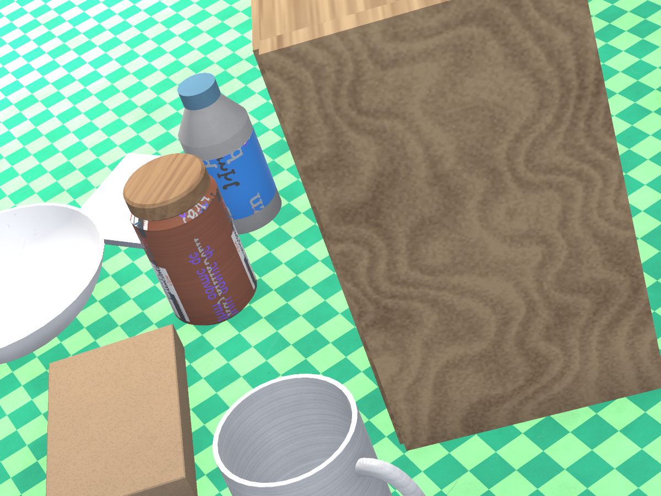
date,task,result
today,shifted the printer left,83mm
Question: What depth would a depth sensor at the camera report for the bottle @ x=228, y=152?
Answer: about 1105mm

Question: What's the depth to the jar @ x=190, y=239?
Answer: about 1020mm

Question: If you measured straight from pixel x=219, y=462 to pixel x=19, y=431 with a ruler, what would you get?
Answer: about 294mm

